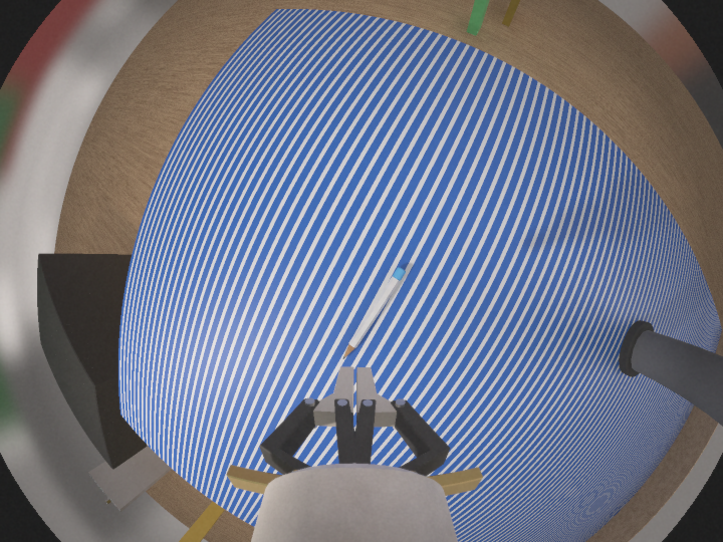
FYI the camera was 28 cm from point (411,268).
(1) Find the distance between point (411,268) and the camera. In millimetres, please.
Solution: 280 mm
